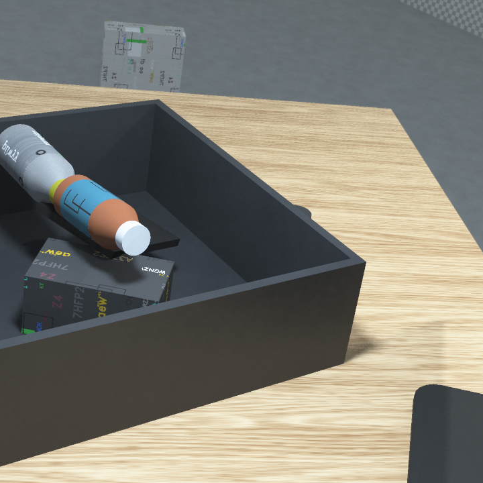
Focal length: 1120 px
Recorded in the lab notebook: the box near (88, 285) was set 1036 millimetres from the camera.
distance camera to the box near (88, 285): 1036 millimetres
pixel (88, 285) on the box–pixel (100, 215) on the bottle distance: 66 millimetres
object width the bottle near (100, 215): 45 millimetres
